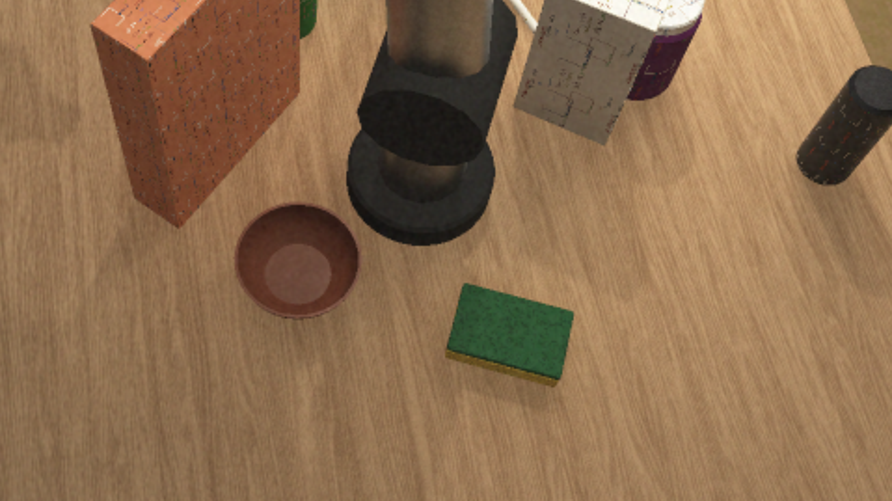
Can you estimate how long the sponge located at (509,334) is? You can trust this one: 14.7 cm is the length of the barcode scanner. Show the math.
Depth ≈ 107.7 cm
Opposite edges: (455, 320), (565, 349)
Size in the image = sqrt((565 - 455)^2 + (349 - 320)^2) = 114 px
Focal length ≈ 1220 px
Physical size = depth * size in the image / focal length = 107.7 * 114 / 1220 = 10.1 cm
